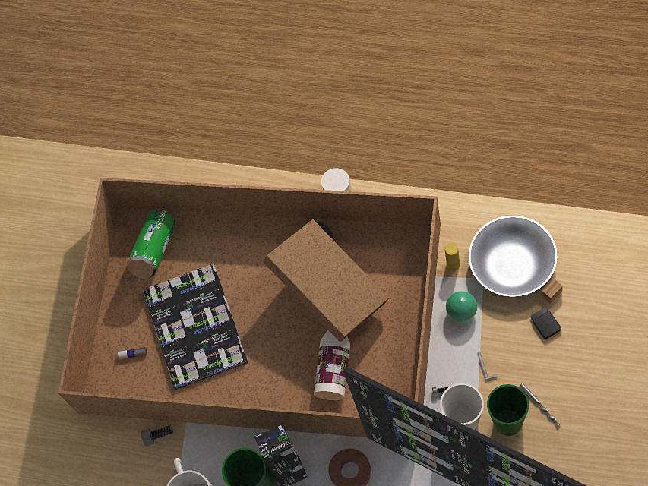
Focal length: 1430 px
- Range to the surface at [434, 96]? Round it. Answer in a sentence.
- The distance between the lens and the surface at [434, 96] is 367 cm.
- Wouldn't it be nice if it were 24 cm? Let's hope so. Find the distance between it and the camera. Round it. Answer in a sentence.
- In camera coordinates, the surface at [434, 96] has a depth of 367 cm.
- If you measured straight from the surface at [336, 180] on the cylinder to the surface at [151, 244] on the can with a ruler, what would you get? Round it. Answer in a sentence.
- Measured in 3D, the distance from the surface at [336, 180] on the cylinder to the surface at [151, 244] on the can is 35 cm.
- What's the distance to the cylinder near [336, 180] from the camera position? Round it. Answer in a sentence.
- In camera coordinates, the cylinder near [336, 180] has a depth of 256 cm.
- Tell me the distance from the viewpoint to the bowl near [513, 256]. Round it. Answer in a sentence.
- Along the camera's viewing axis, the bowl near [513, 256] is 250 cm out.
